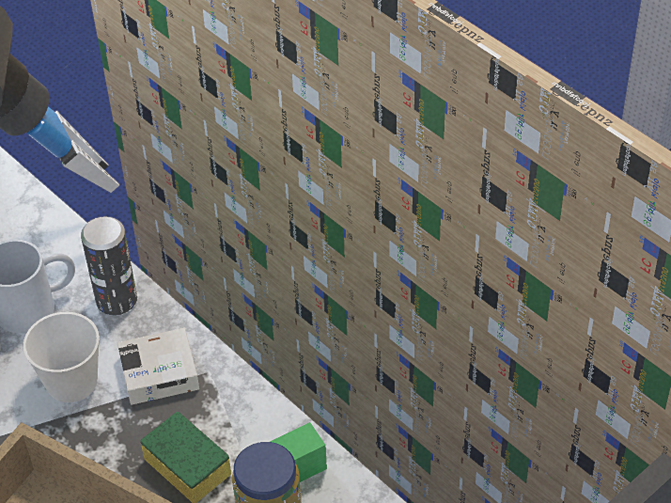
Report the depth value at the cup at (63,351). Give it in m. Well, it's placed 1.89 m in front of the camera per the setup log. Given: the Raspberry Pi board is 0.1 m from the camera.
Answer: 1.89 m
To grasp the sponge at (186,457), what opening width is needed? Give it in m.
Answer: 0.07 m
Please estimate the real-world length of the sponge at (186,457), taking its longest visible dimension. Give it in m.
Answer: 0.1 m
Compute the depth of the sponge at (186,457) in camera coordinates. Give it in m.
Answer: 1.76 m
